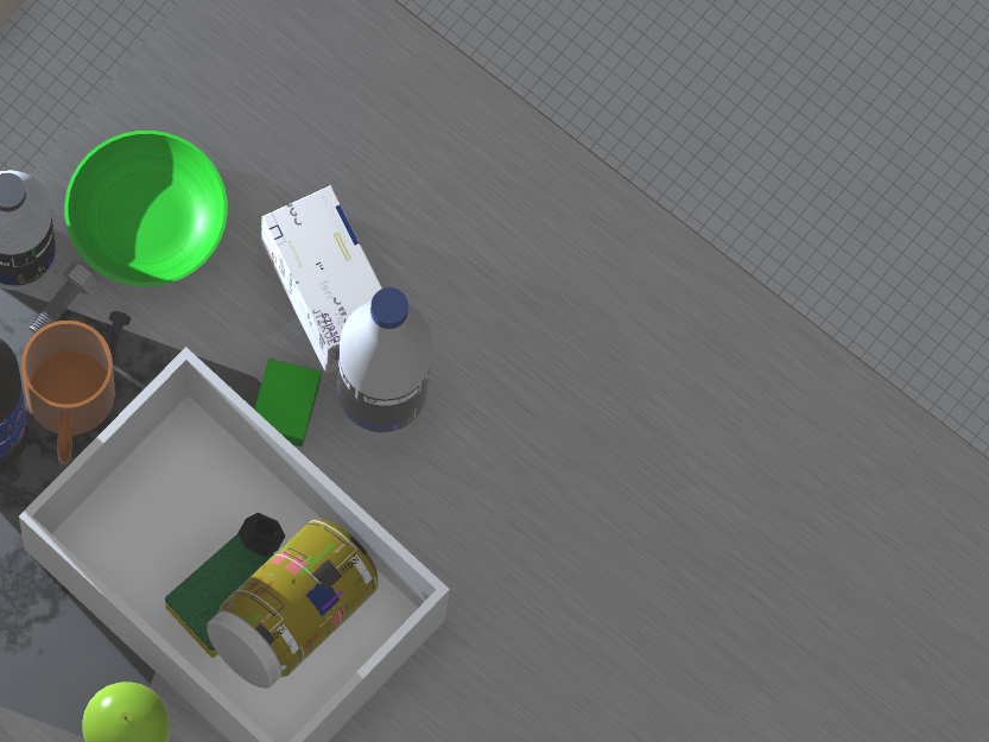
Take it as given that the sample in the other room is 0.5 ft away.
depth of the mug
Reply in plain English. Around 15.4 ft.
